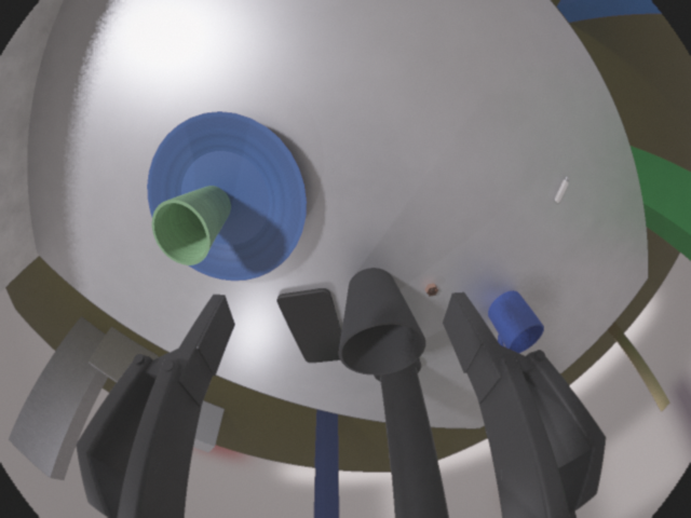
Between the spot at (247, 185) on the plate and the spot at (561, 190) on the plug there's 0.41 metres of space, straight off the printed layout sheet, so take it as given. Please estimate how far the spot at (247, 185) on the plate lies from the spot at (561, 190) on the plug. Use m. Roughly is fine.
0.41 metres

